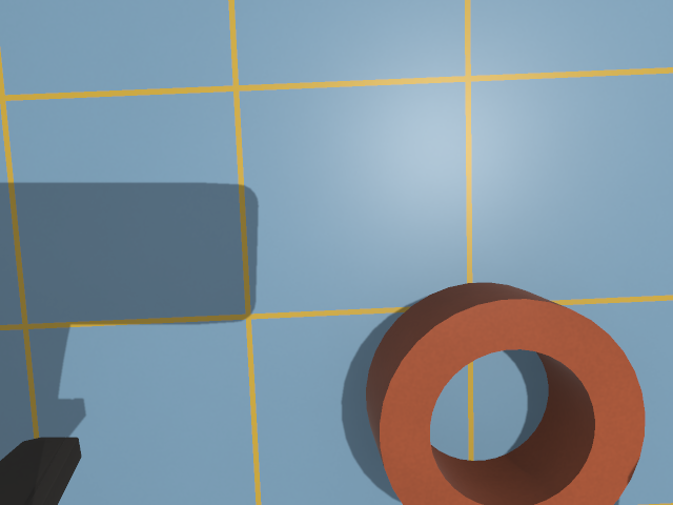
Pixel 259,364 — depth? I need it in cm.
12 cm

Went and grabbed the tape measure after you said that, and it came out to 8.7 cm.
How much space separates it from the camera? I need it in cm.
8.7 cm

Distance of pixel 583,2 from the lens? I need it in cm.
8.5 cm

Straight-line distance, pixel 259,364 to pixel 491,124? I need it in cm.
5.3 cm

